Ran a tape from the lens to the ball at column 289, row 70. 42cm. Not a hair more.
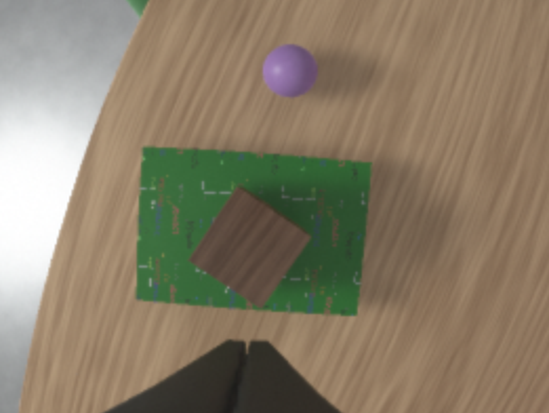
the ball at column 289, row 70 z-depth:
42cm.
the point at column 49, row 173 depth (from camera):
154.8cm.
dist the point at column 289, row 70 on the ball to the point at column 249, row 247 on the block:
17.6cm.
